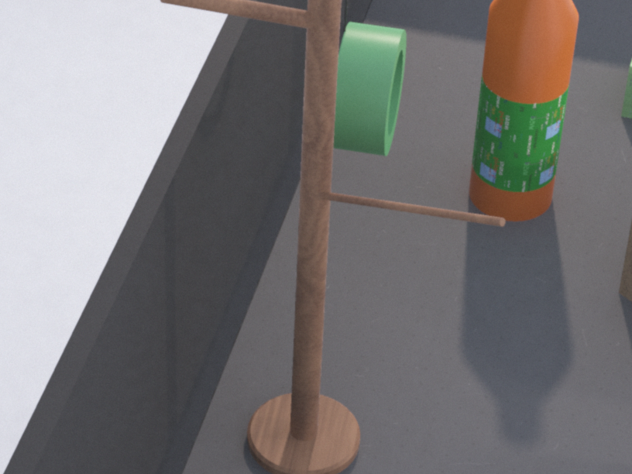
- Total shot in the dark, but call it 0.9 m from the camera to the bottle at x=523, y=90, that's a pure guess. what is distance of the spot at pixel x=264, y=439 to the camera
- 1.89 m
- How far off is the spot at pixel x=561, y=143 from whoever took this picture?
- 2.26 m
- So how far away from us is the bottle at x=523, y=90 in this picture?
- 2.04 m
